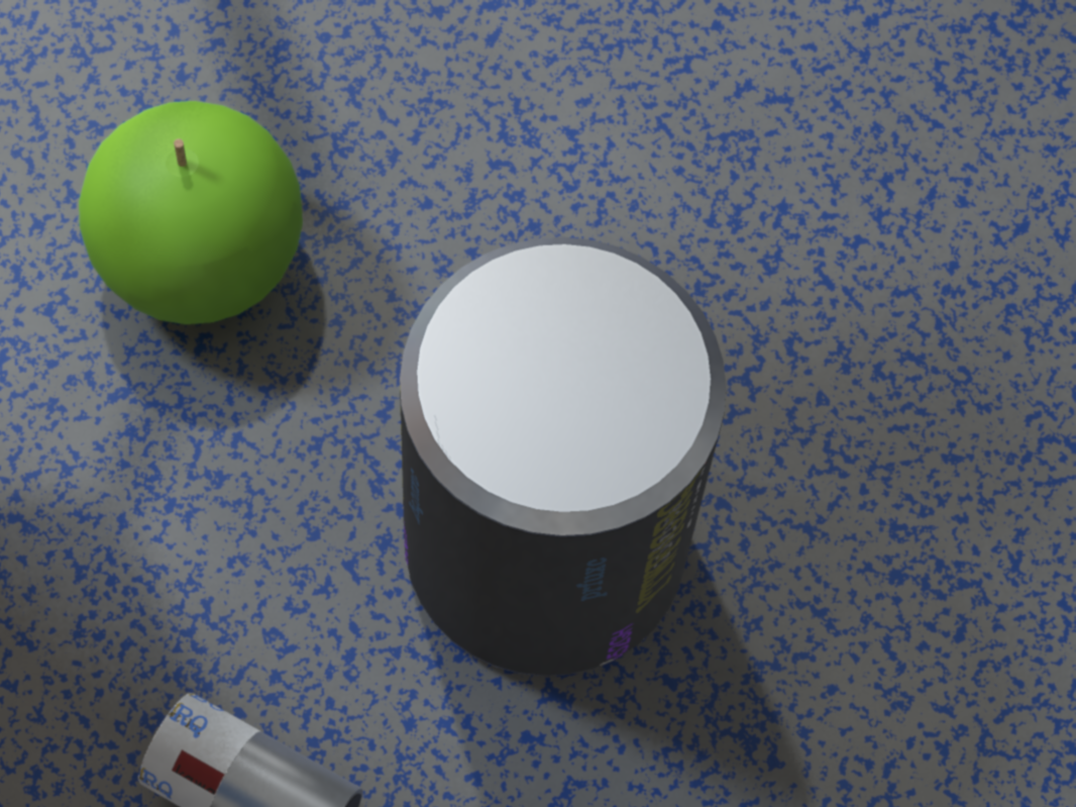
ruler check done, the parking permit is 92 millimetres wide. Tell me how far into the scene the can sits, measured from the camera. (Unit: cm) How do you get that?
Real size ≈ 7.2 cm
Edges: (401, 416), (703, 495)
Apparent size = √((703 - 401)² + (495 - 416)²) = 312 px
Focal length ≈ 2580 px
Distance from the camera = focal length × real size / apparent size = 2580 × 7.2 / 312 = 59.5 cm
